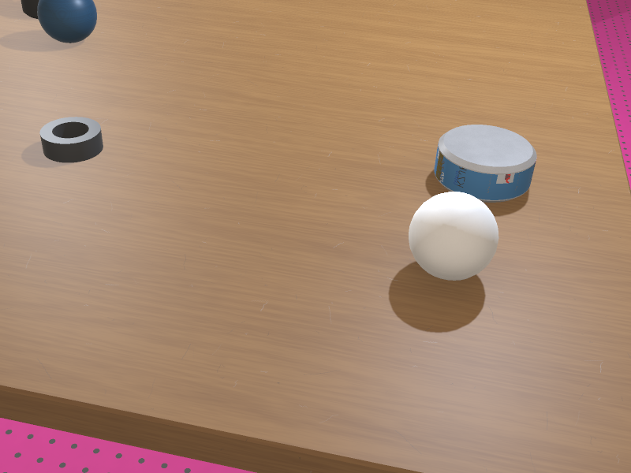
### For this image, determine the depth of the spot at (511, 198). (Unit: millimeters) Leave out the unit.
642

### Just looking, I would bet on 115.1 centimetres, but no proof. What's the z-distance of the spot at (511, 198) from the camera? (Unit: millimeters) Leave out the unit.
642

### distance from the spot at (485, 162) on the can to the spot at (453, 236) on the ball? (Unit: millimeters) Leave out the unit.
140

